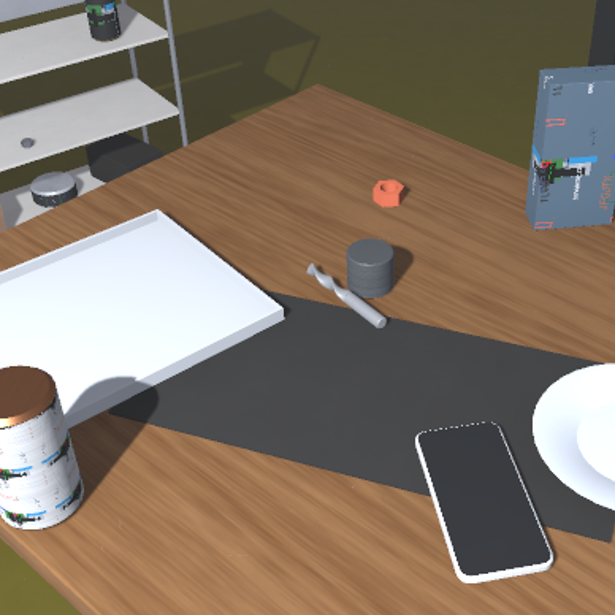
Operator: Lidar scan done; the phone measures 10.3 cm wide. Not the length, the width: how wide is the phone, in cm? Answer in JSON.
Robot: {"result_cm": 10.3}
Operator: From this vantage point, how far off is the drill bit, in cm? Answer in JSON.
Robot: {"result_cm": 136.7}
